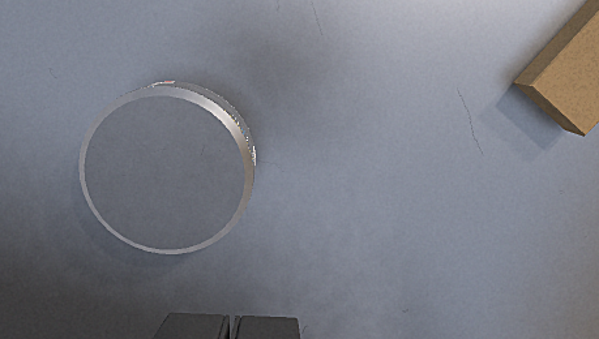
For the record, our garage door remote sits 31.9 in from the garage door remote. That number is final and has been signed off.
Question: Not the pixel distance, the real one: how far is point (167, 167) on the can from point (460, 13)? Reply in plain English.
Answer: Measured in 3D, the distance from point (167, 167) on the can to point (460, 13) is 6.6 in.

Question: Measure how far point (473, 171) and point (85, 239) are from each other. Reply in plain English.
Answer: The Euclidean distance from point (473, 171) to point (85, 239) measures 8.7 in.

